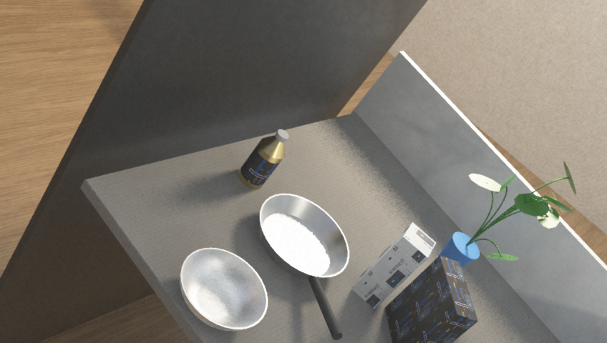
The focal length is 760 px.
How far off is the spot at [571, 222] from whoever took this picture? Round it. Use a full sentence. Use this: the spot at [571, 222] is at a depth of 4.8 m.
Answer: The distance between the lens and the spot at [571, 222] is 4.8 m.
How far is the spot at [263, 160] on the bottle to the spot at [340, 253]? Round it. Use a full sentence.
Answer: Between the spot at [263, 160] on the bottle and the spot at [340, 253], the distance is 0.3 m.
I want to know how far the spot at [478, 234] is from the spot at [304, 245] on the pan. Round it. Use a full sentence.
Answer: The distance from the spot at [304, 245] on the pan to the spot at [478, 234] is 0.5 m.
